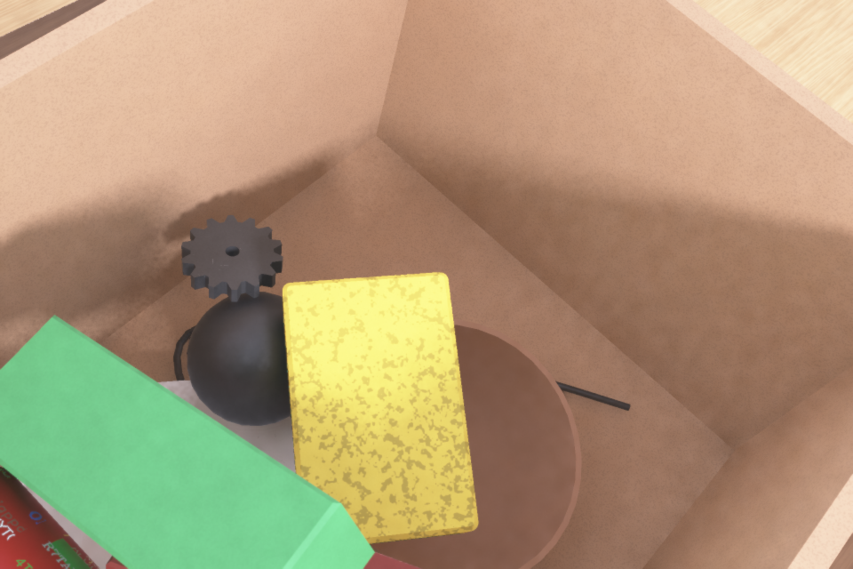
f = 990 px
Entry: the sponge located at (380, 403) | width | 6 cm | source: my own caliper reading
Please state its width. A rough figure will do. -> 6 cm
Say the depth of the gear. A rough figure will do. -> 38 cm
